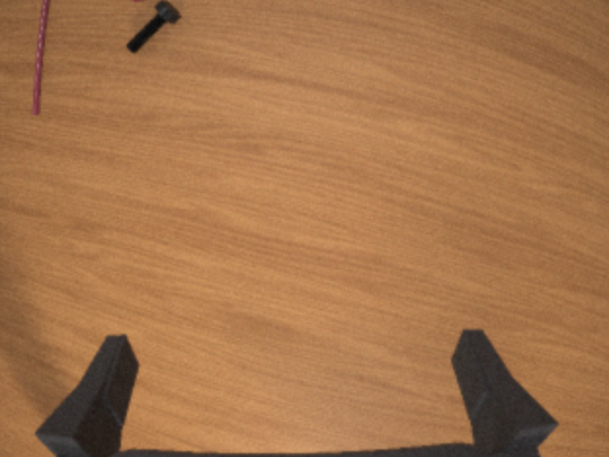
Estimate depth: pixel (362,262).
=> approx. 226 millimetres
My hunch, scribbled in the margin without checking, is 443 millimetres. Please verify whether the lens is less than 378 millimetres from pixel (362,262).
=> yes
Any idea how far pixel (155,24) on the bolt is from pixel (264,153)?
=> approx. 93 millimetres
